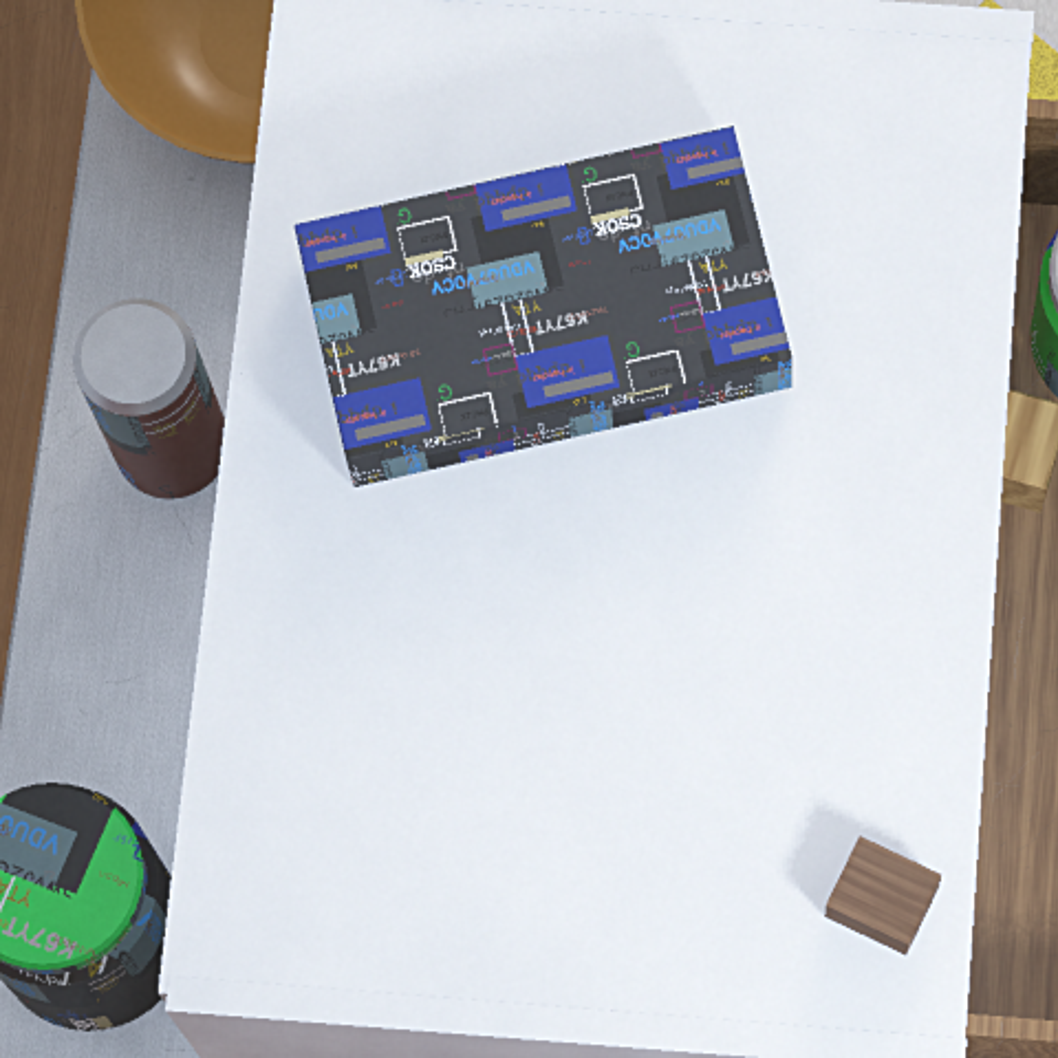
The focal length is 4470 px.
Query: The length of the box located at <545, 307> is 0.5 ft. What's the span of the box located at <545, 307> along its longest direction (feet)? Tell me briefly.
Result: 0.5 ft.
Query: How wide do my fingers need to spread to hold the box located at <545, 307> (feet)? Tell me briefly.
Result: 0.3 ft wide.
